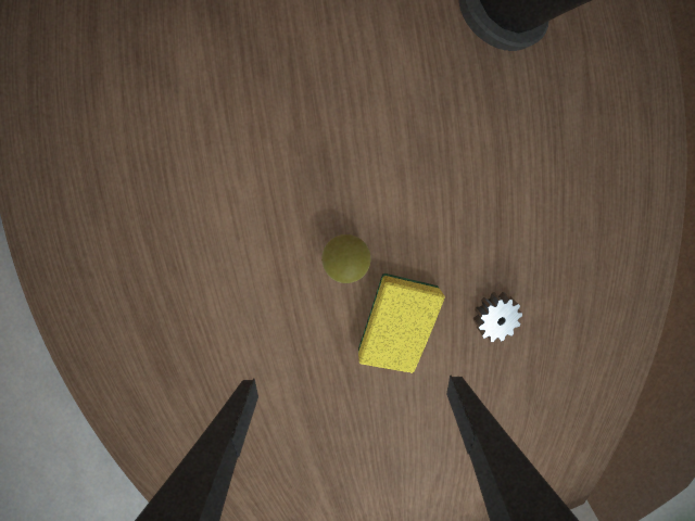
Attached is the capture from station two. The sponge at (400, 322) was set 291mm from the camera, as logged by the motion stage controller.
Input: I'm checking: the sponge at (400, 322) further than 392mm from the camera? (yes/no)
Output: no
